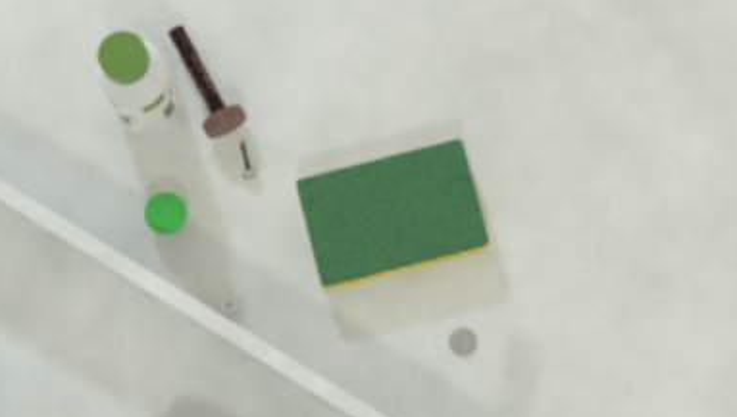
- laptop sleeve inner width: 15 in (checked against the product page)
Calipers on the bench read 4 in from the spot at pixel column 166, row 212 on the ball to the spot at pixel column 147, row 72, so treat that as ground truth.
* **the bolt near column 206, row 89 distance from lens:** 48 in
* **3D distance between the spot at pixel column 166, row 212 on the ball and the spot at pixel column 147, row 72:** 4 in
